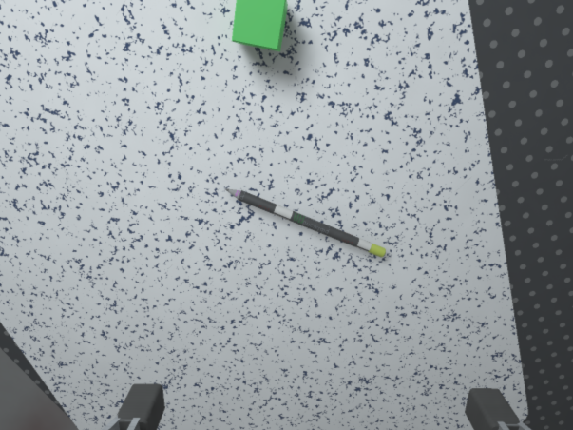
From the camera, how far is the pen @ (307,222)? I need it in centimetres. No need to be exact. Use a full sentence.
The distance from the camera to the pen @ (307,222) is 28cm.

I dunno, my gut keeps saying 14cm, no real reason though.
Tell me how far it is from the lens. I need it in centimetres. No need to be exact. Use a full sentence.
The pen @ (307,222) has a depth from the camera of 28cm.

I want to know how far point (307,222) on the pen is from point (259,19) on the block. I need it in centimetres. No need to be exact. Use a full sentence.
The direct distance between point (307,222) on the pen and point (259,19) on the block works out to 14cm.

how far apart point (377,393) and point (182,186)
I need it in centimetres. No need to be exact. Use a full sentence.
The vector from point (377,393) to point (182,186) has a length of 25cm.

